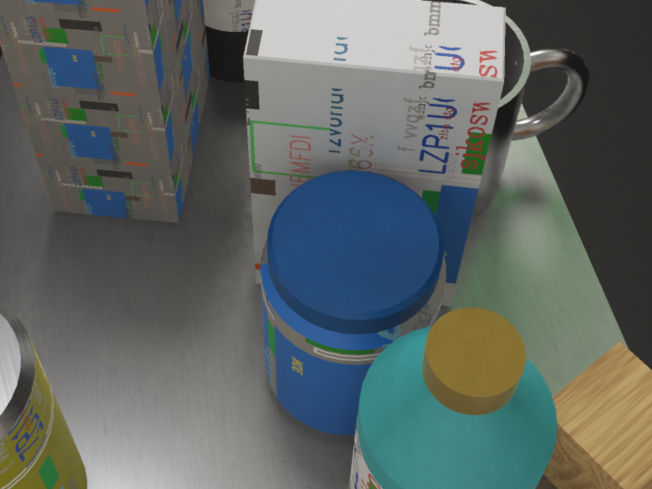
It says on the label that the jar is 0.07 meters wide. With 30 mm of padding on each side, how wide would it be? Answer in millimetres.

130 mm

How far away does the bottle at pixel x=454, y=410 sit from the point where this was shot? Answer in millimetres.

342 mm

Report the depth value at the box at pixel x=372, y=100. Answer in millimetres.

408 mm

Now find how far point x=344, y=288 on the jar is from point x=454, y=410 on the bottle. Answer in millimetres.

76 mm

